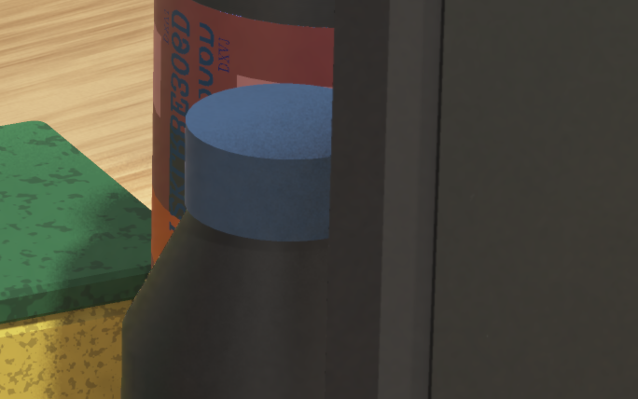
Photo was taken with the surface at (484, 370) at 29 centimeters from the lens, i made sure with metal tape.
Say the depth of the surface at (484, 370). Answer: 29 centimeters
